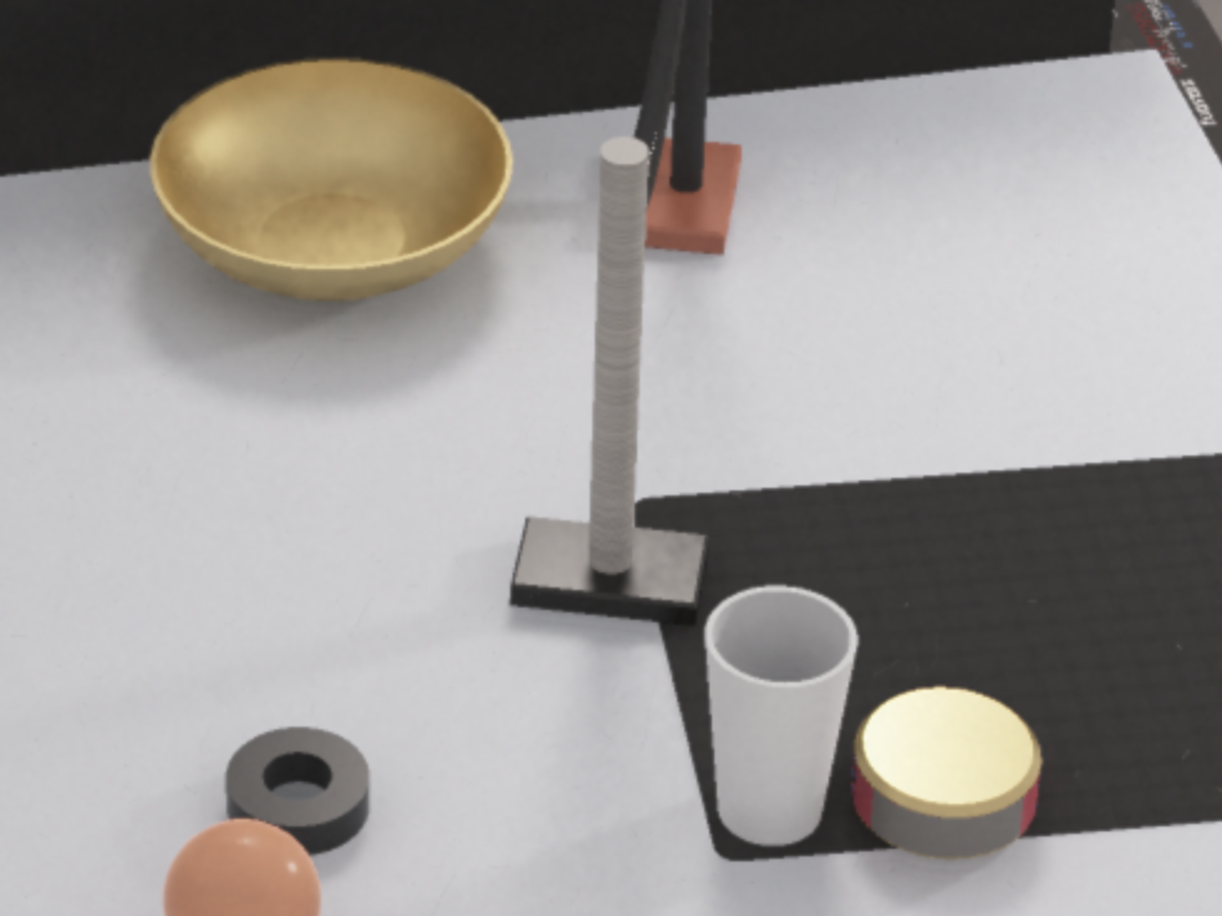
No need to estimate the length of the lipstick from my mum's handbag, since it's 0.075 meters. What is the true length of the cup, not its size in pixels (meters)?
0.12 meters

